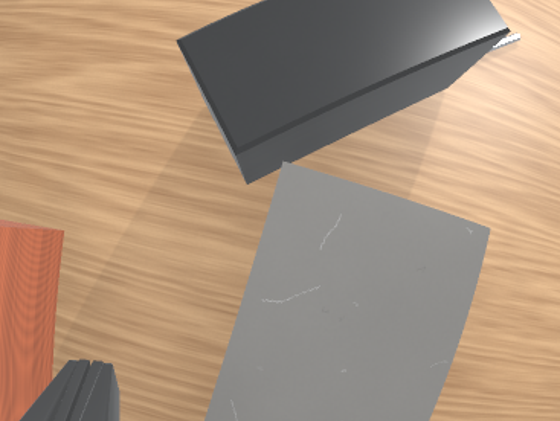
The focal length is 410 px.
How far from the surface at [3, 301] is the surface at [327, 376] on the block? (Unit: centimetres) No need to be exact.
9
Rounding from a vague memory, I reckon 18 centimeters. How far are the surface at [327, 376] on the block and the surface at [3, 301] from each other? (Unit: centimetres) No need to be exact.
9
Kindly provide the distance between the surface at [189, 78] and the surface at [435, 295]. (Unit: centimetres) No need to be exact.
10
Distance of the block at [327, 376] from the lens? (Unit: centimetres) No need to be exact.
8
